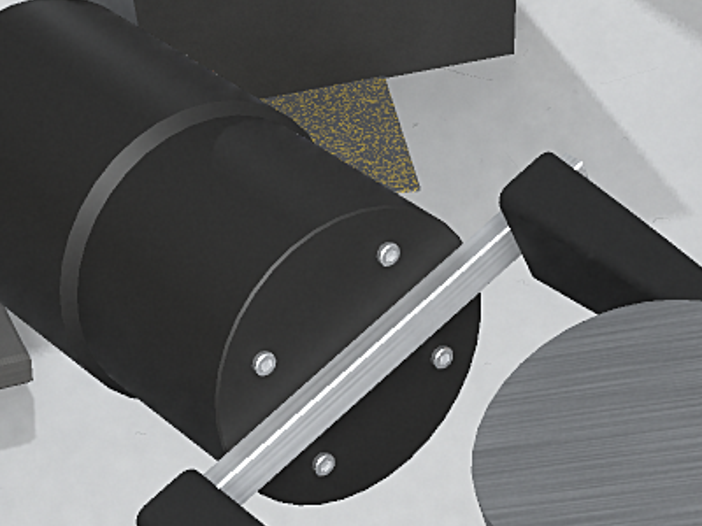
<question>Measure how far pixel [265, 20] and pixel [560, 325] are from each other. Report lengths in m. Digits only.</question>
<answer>0.221</answer>
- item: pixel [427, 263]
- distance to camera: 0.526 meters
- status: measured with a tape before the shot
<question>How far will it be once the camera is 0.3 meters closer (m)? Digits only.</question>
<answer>0.226</answer>
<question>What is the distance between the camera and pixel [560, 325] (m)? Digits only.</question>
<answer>1.061</answer>
